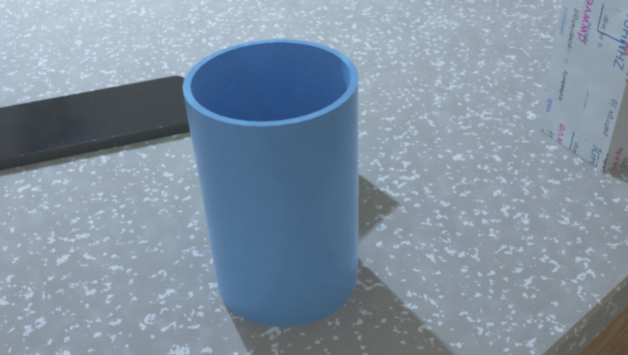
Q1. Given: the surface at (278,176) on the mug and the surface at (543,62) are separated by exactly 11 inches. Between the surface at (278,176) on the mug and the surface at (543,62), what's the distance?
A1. 11 inches

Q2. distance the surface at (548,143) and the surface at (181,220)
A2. 7.9 inches

